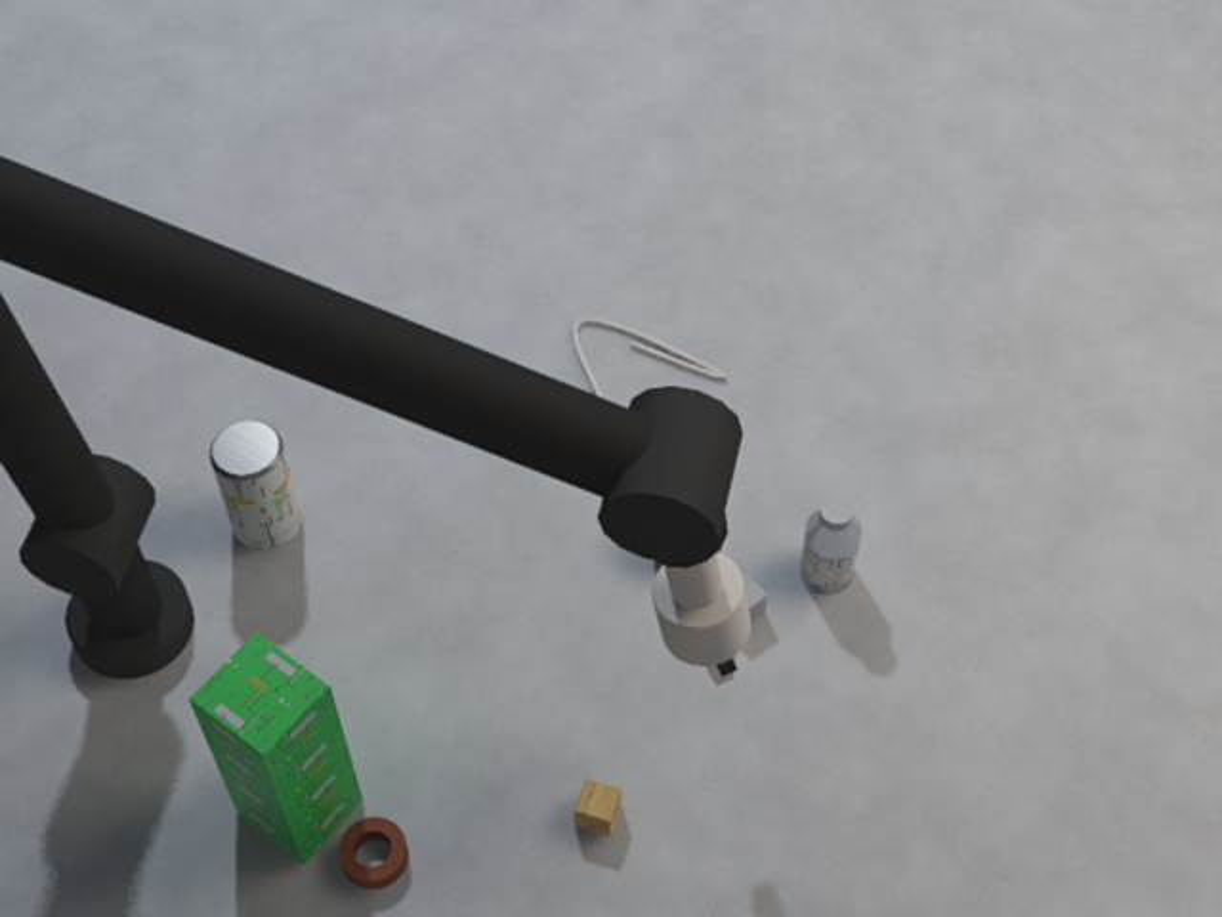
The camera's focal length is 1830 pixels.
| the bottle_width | 0.05 m |
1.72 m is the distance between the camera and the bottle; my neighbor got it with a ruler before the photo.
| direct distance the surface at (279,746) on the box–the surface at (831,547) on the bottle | 0.56 m |
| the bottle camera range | 1.72 m |
